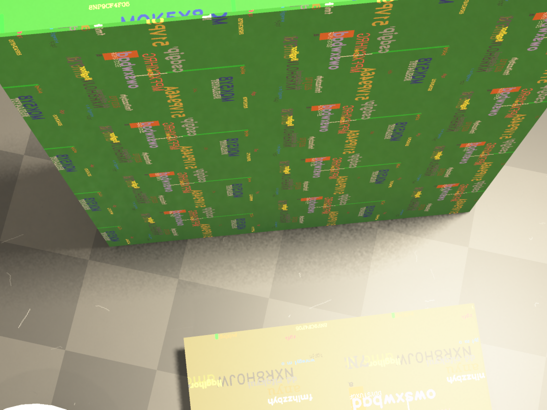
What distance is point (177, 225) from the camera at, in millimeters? around 549 millimetres
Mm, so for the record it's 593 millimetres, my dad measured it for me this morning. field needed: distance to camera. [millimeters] 593 millimetres
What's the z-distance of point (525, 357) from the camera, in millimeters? around 612 millimetres
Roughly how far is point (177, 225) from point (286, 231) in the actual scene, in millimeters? around 70 millimetres
